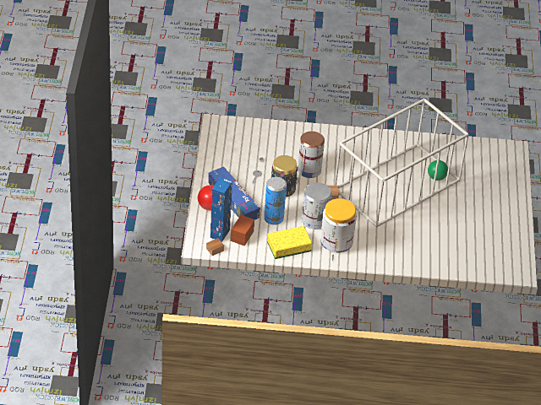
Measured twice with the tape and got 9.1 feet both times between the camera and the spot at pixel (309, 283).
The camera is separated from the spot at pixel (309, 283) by 9.1 feet.
